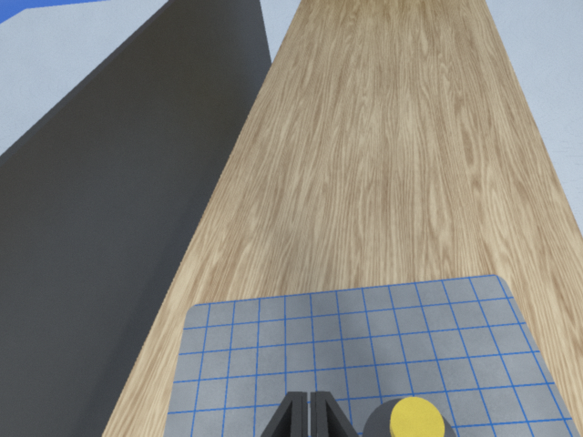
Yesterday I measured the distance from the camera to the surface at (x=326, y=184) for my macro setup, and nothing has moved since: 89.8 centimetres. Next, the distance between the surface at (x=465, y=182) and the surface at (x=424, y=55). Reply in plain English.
I get 61.2 centimetres.
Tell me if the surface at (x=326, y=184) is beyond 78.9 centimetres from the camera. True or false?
True.
